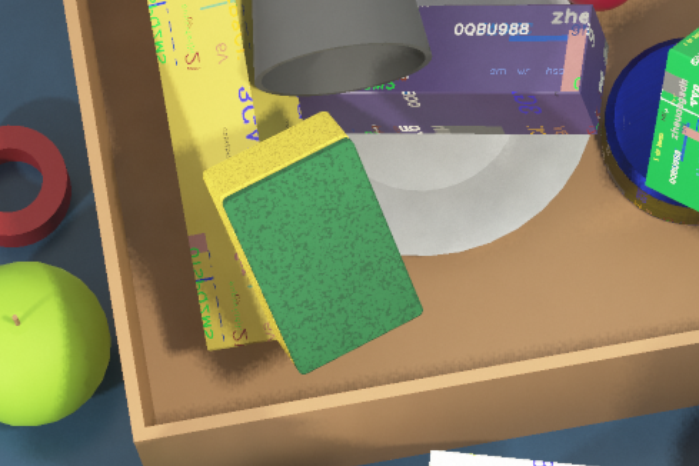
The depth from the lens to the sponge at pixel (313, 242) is 1.2 meters.
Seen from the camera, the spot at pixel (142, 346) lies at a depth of 1.3 meters.
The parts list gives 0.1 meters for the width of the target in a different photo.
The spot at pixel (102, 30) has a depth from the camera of 1.4 meters.
